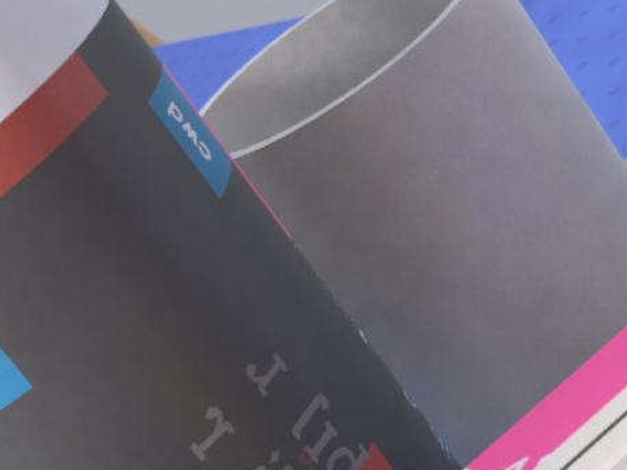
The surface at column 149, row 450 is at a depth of 31.5 cm.
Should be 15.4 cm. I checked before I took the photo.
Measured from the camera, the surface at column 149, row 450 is 15.4 cm away.
